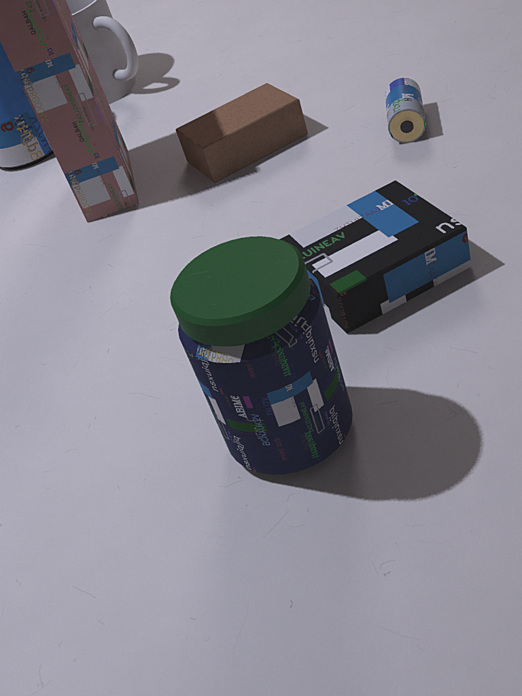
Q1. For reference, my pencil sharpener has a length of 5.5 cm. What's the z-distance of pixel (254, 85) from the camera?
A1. Approx. 72.8 cm.

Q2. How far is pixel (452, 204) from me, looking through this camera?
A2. Approx. 51.6 cm.

